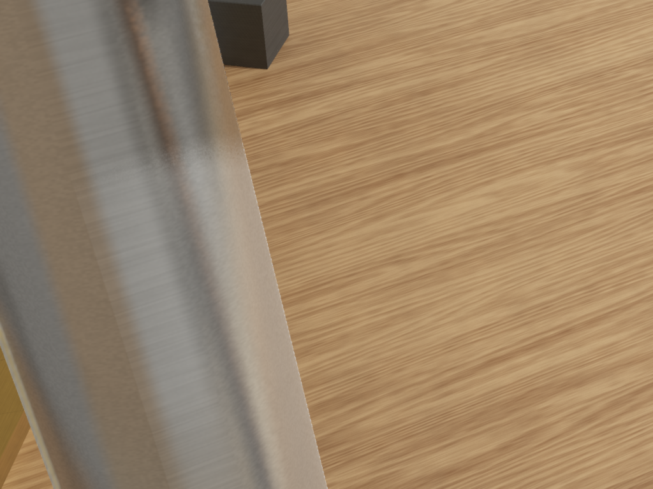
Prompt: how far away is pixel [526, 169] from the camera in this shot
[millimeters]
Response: 673

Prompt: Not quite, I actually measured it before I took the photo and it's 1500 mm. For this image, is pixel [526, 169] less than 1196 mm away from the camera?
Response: no

